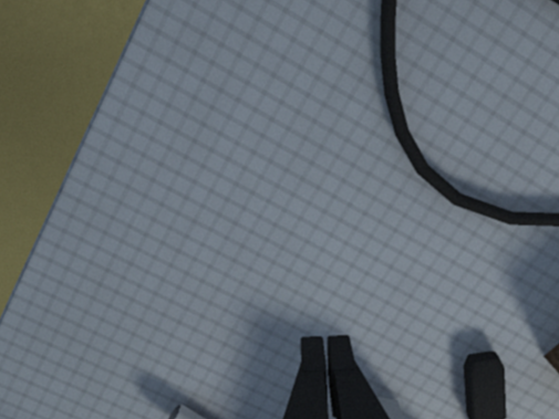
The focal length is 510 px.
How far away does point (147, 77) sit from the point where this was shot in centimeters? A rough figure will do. Approximately 22 centimeters
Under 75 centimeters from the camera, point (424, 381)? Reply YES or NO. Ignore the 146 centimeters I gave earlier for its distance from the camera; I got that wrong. YES
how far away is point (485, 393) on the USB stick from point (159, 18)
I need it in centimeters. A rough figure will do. Approximately 24 centimeters
